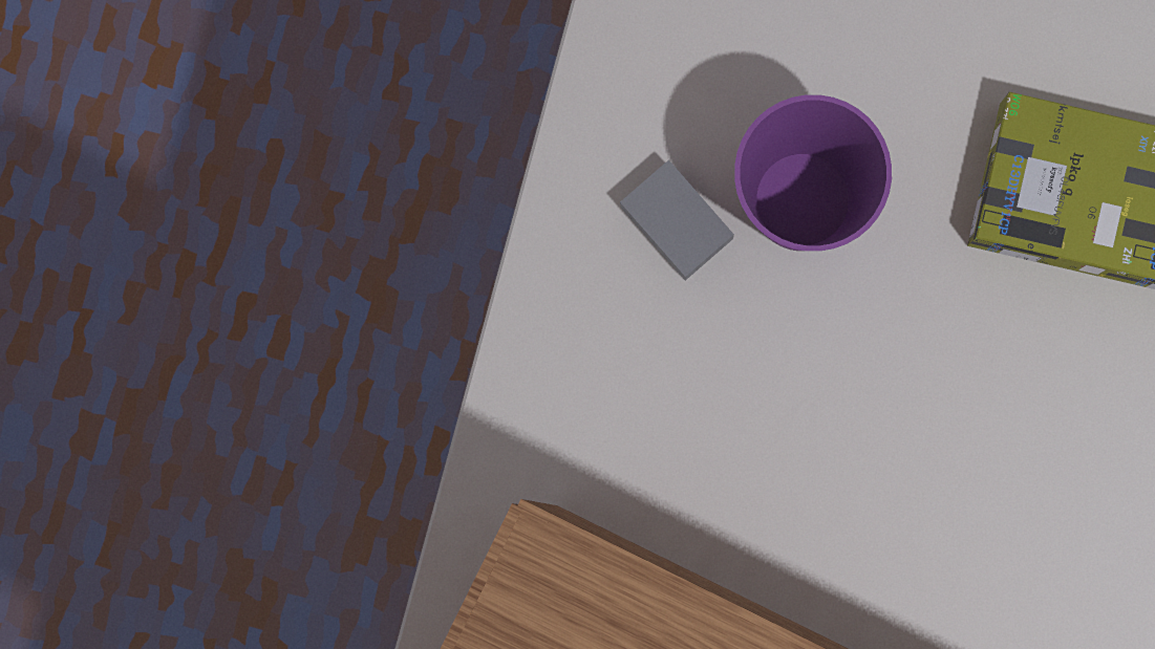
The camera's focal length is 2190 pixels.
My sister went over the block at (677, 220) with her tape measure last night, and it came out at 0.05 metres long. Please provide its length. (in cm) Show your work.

Actual size = 5.0 cm (as stated)
There's nothing to calculate: the length is 5.0 cm.
